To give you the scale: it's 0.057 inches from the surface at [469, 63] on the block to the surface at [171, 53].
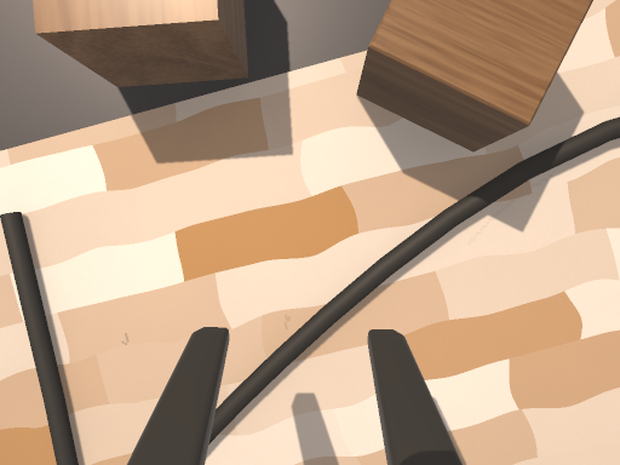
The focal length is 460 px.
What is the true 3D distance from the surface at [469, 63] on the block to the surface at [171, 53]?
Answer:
I think there's been a mix-up: it looks like 2.7 inches, not 0.057 inches.
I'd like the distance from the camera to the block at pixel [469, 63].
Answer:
The block at pixel [469, 63] sits about 3.6 inches away.
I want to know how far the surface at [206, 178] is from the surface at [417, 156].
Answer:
My estimate is 2.3 inches.
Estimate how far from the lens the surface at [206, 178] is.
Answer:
It's about 5.1 inches away.
